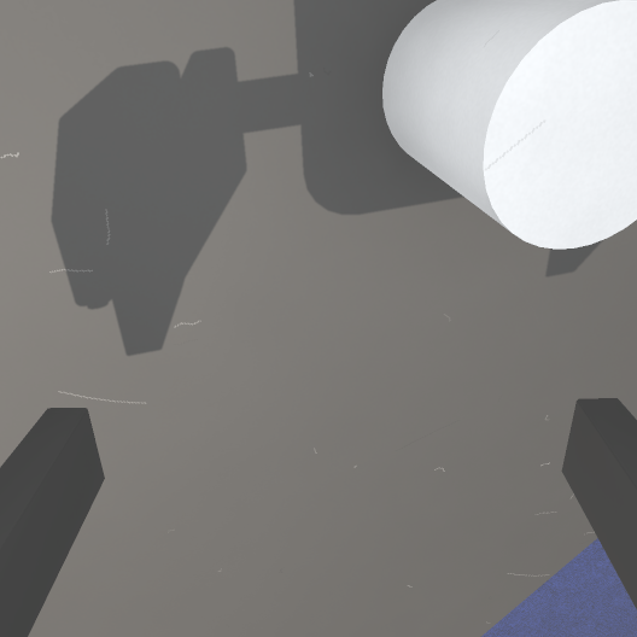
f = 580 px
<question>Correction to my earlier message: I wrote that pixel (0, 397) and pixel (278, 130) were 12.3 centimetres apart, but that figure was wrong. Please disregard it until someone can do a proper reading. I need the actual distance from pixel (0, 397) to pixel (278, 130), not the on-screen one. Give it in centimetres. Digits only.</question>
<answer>9.8</answer>
